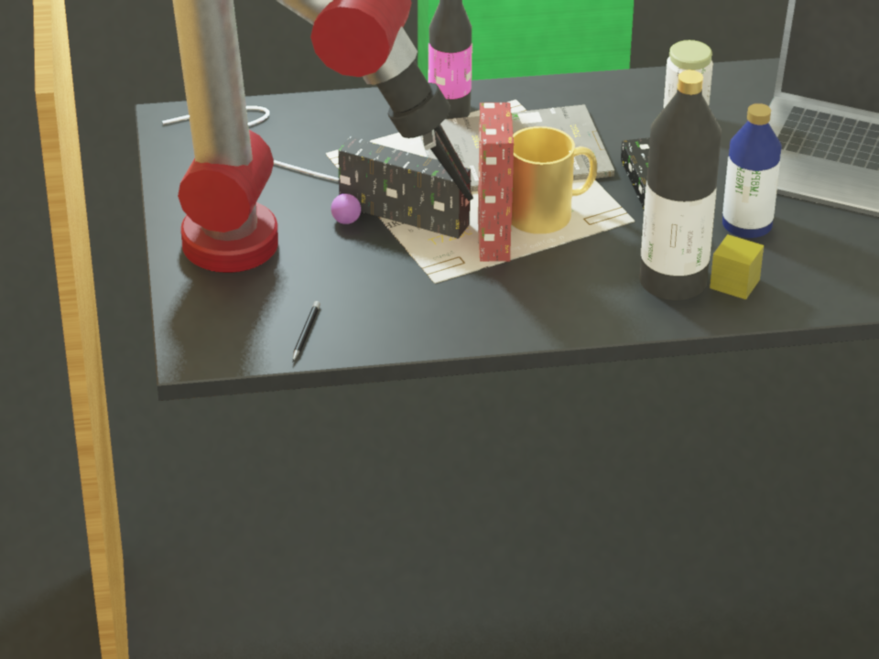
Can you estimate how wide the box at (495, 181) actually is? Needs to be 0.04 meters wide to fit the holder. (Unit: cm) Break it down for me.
Distance ≈ 303.6 cm
Endpoints: (478, 181), (512, 182)
Apparent span = √((512 − 478)² + (182 − 181)²) = 34 px
Focal length ≈ 2380 px
Actual span = distance × apparent span ÷ focal length = 303.6 × 34 ÷ 2380 = 4.3 cm
